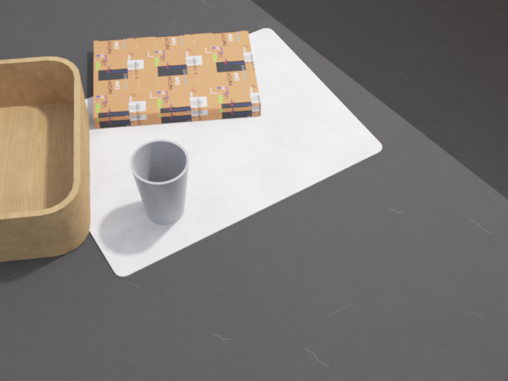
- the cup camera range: 97.1 cm
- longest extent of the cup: 10.8 cm
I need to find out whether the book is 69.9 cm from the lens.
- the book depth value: 110.7 cm
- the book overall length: 22.7 cm
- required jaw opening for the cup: 6 cm
